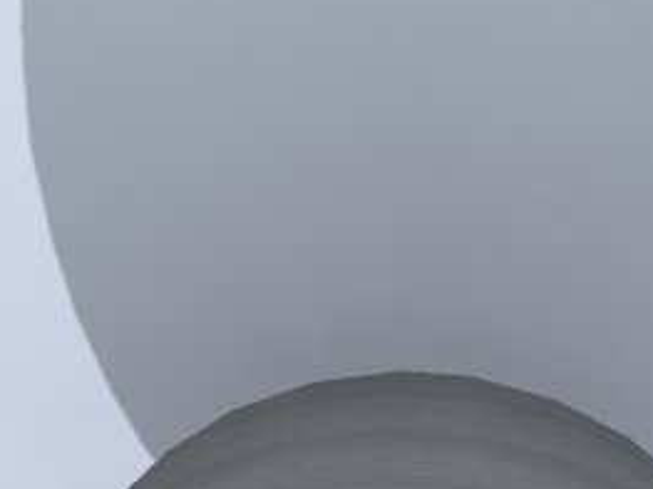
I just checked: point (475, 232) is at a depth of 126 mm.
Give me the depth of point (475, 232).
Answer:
126 mm
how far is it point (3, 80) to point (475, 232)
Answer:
45 mm
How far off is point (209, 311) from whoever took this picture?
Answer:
132 mm
